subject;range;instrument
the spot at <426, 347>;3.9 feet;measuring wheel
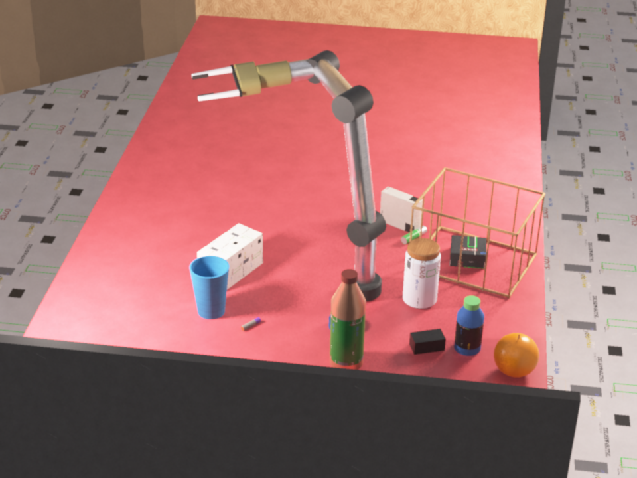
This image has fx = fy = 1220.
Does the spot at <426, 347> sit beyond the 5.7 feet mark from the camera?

no

